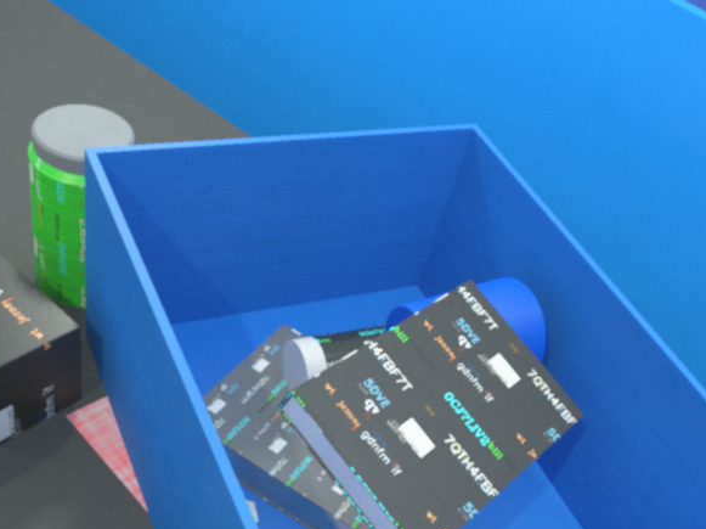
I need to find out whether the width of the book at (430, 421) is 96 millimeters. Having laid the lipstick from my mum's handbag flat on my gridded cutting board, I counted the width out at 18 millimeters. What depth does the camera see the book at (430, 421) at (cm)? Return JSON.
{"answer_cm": 51.4}
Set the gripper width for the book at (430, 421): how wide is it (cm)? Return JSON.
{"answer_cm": 11.7}
